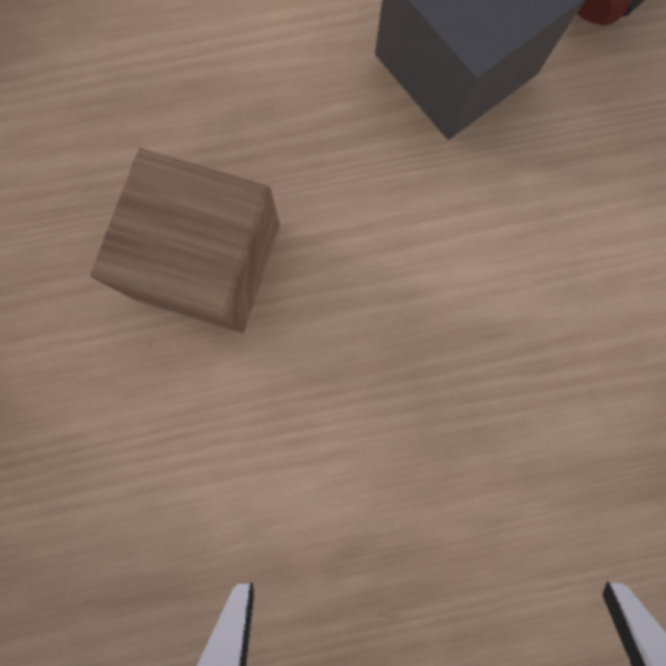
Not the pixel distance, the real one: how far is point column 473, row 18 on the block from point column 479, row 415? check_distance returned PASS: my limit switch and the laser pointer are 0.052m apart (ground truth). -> 0.122m
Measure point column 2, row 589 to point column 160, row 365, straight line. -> 0.083m
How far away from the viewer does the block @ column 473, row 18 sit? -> 0.171m
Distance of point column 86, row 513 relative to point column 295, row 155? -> 0.137m
